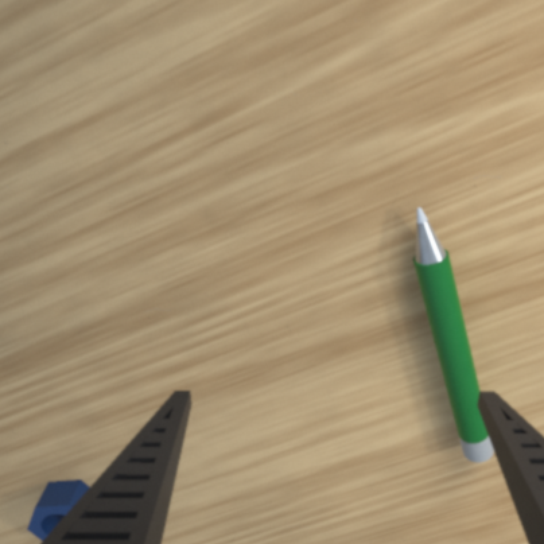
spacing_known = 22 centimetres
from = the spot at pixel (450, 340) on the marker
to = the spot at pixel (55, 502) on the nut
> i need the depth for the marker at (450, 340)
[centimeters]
Depth: 24 centimetres.
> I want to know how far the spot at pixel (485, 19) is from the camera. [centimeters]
That's 19 centimetres.
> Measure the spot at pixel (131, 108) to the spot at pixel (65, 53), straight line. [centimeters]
It comes to 3 centimetres.
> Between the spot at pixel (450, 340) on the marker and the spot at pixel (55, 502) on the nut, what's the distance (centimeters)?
That's given as 22 centimetres.
